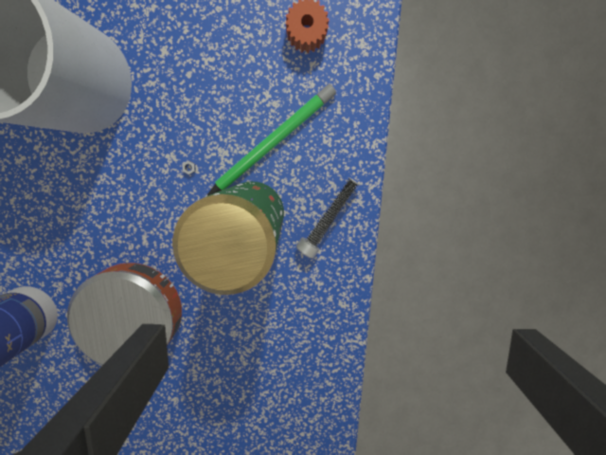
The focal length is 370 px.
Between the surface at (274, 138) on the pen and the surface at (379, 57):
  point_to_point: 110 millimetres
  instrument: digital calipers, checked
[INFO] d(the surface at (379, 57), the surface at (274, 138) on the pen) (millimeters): 110
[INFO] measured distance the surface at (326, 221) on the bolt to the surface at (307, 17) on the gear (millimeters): 160
